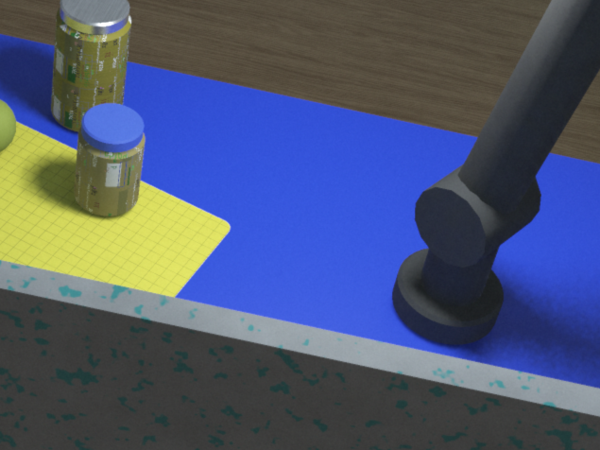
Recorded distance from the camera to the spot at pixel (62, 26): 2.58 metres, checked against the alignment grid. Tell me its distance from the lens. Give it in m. 2.58 metres
